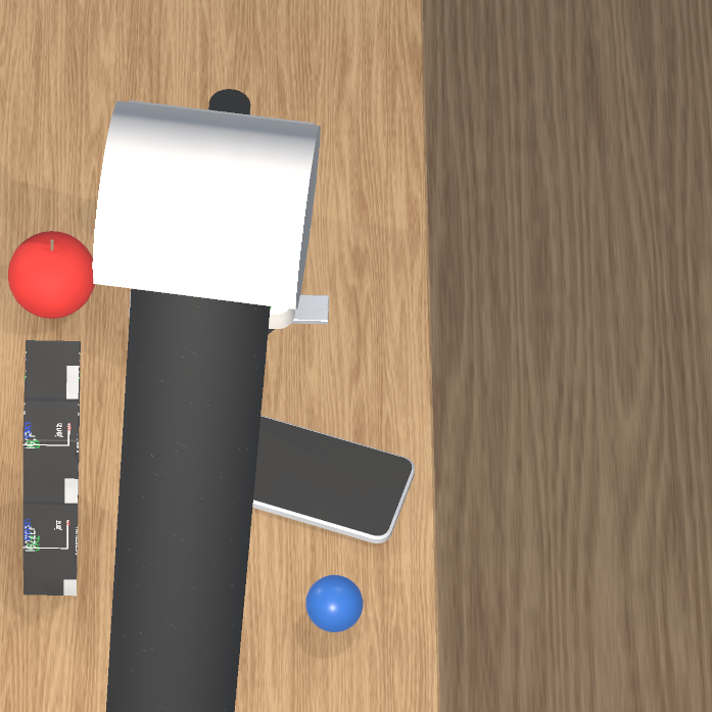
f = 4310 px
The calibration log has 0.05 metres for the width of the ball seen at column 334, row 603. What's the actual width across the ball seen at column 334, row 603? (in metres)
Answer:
0.05 metres.
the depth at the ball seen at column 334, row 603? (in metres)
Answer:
Around 3.84 metres.
